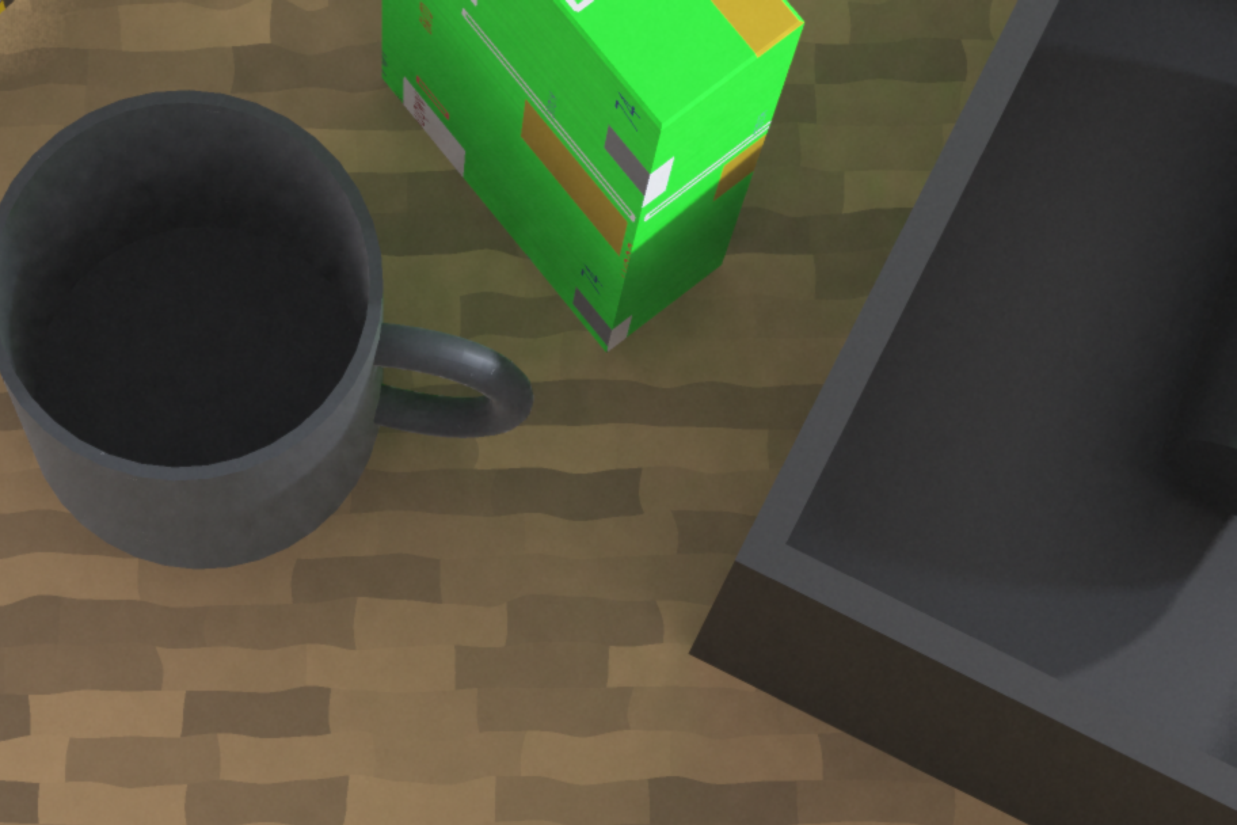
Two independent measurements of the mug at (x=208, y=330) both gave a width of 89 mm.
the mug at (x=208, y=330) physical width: 89 mm
